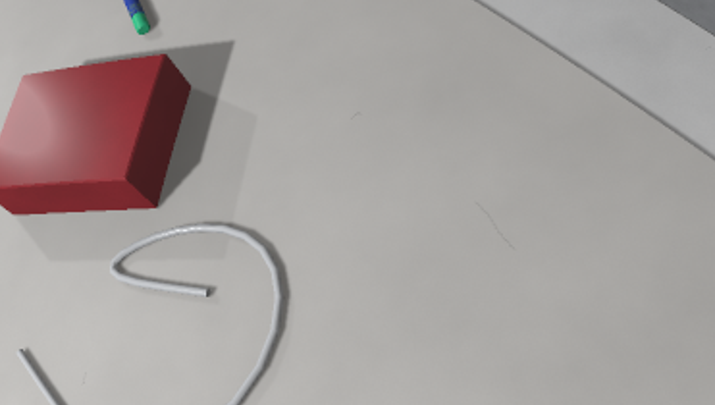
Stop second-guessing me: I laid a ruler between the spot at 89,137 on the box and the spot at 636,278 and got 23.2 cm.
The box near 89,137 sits 35.6 cm from the camera.
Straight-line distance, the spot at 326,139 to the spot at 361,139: 1.5 cm.
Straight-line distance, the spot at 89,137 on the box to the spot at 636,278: 23.2 cm.
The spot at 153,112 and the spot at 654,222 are 21 cm apart.
